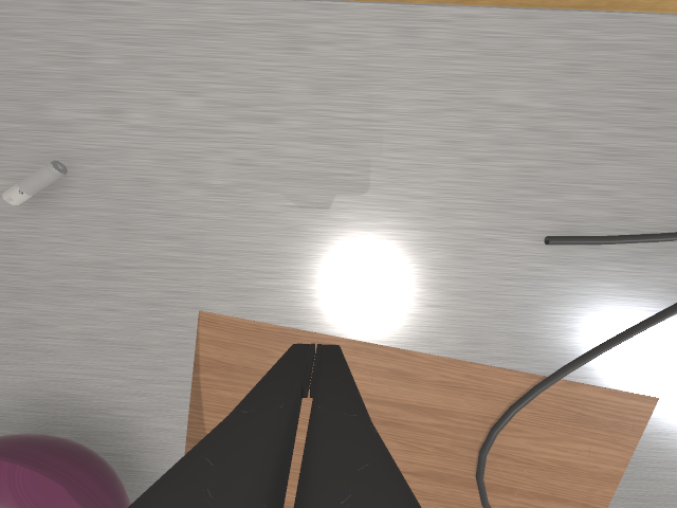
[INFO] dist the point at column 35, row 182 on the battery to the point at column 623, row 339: 419 millimetres
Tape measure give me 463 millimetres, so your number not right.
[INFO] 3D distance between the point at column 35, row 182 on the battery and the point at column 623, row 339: 463 millimetres
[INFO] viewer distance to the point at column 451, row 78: 220 millimetres
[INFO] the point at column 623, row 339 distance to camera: 251 millimetres
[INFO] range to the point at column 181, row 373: 277 millimetres
